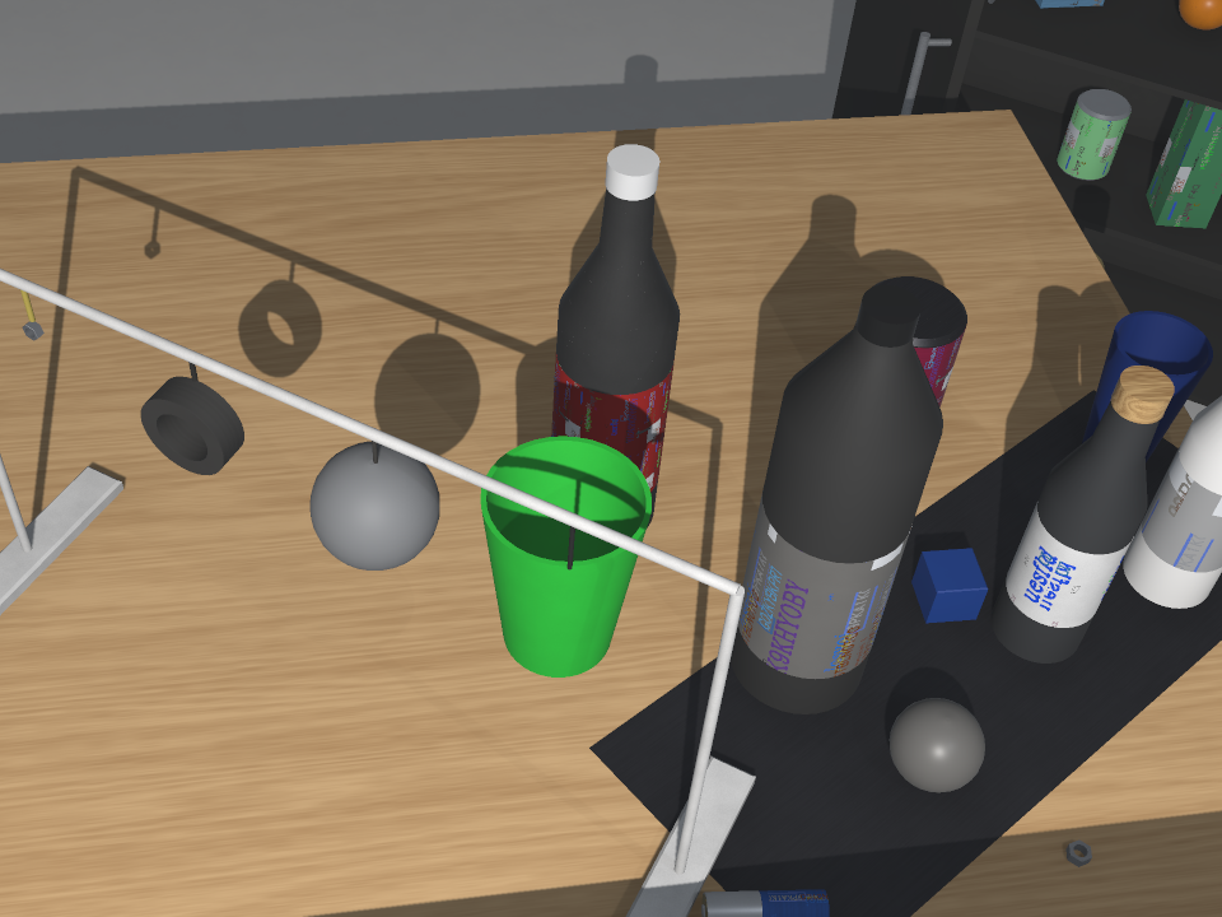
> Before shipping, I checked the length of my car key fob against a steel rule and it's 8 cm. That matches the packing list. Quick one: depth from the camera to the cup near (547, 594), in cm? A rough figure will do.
approx. 76 cm
